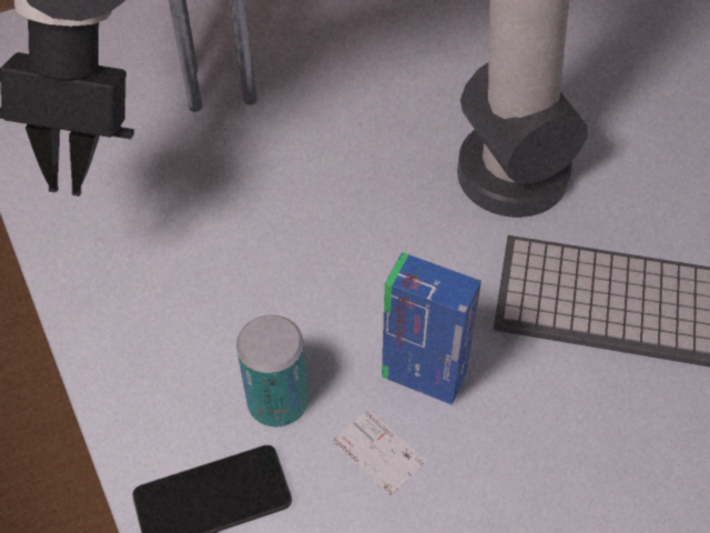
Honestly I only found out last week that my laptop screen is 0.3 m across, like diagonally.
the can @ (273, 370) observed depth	0.983 m
